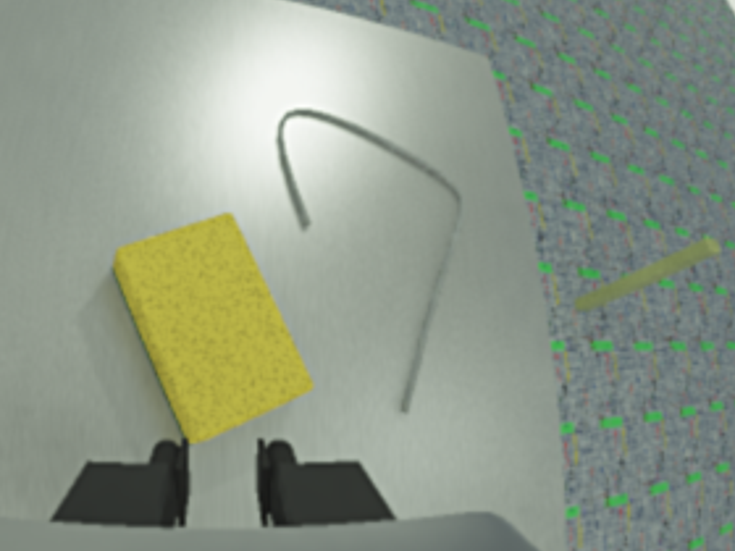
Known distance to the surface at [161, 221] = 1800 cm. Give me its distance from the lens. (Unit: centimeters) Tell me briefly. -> I think there's been a mix-up: it looks like 34 cm, not 1800 cm.
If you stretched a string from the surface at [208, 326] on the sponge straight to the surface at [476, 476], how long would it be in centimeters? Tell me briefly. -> That's roughly 21.5 cm.
